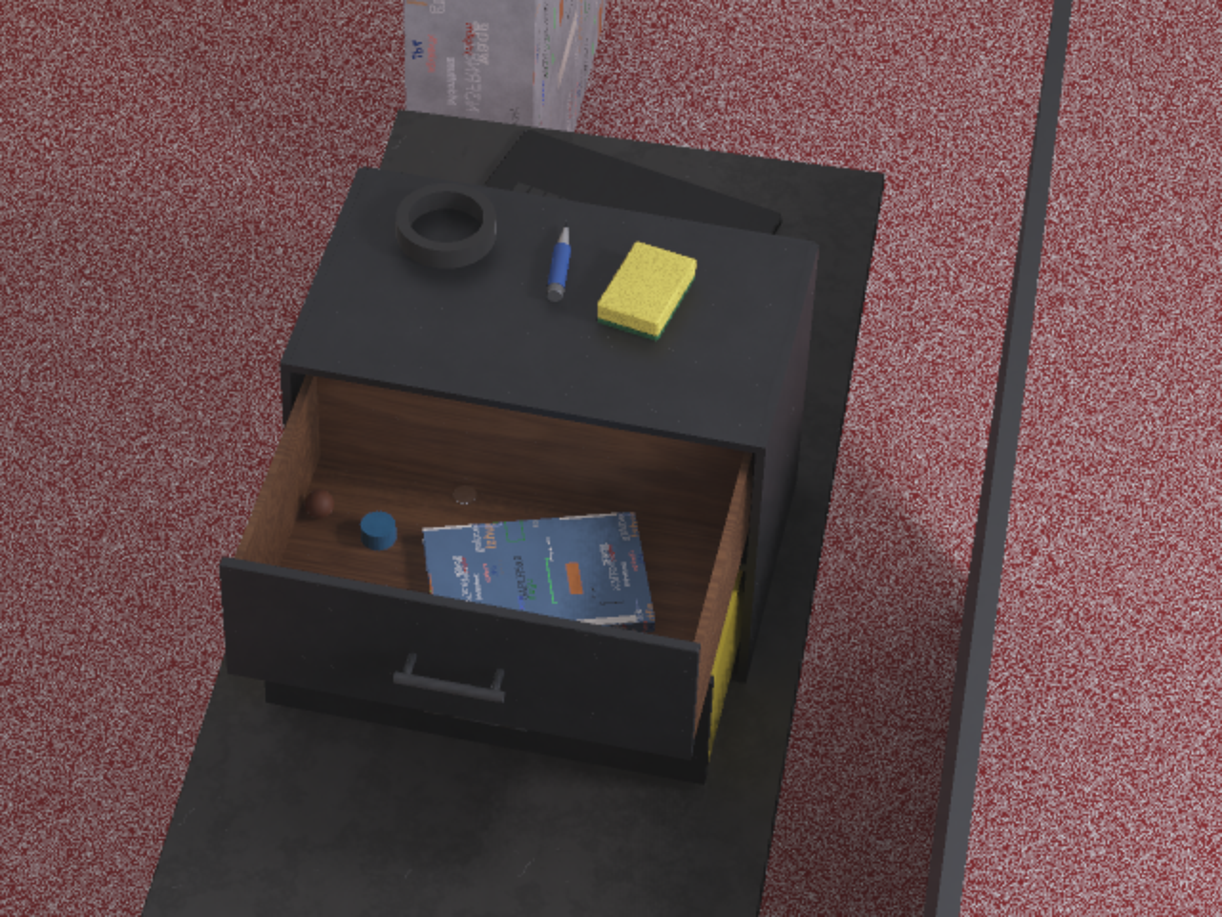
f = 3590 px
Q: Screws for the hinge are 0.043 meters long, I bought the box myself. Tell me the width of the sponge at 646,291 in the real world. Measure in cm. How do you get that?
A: Distance from the camera ~ 354.0 cm
Edge pixels: (617, 273), (676, 309)
Span in pixels = sqrt((676 - 617)**2 + (309 - 273)**2) = 69 px
Actual span = distance from the camera * span in pixels / focal length = 354.0 * 69 / 3590 = 6.8 cm
